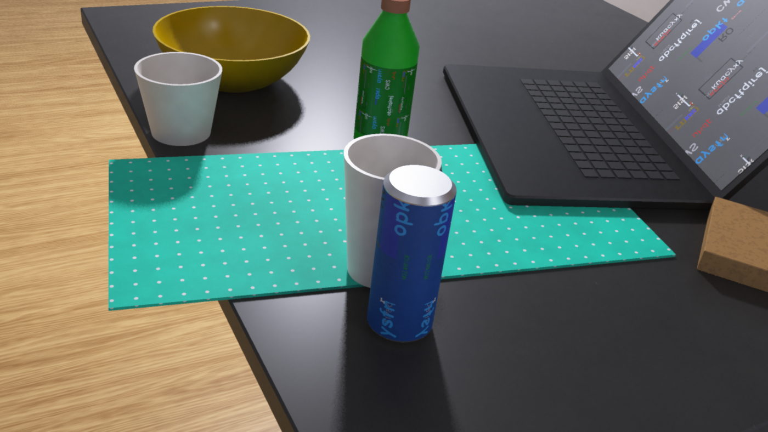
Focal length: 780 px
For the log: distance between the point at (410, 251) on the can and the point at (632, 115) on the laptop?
About 21.7 inches
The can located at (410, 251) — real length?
About 5.4 inches
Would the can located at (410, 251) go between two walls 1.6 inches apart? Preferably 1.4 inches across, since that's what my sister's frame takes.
No
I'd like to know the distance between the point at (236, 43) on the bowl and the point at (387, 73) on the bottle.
About 12.4 inches
